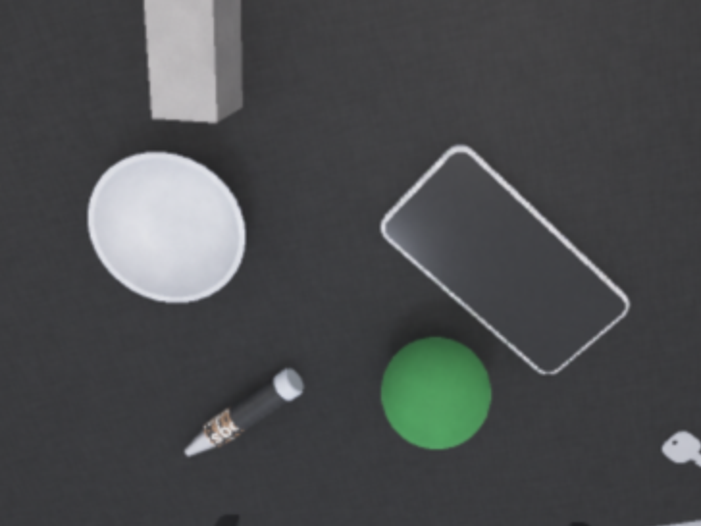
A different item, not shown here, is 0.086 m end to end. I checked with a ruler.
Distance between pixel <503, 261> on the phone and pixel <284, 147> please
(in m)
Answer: 0.147 m
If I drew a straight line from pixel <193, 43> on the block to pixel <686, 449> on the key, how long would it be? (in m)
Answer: 0.399 m
